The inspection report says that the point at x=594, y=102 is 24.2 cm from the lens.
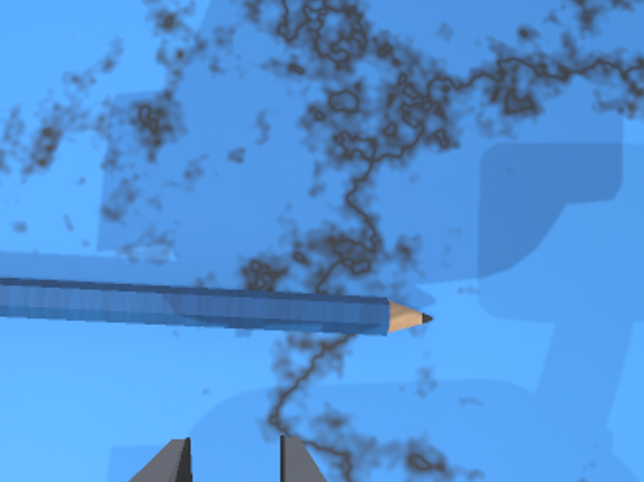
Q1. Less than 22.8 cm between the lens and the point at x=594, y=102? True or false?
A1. False

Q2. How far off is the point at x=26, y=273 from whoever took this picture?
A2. That's 21.3 cm.

